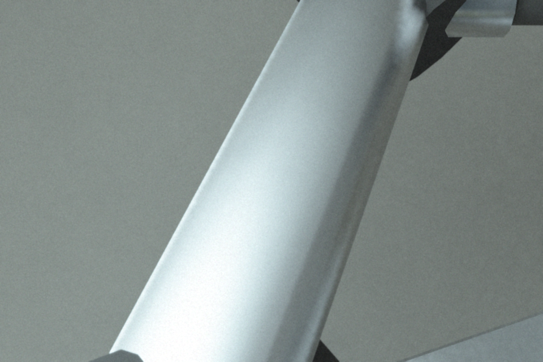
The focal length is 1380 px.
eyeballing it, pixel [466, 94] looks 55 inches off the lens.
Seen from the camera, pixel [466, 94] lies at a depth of 61 inches.
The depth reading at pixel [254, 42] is 62 inches.
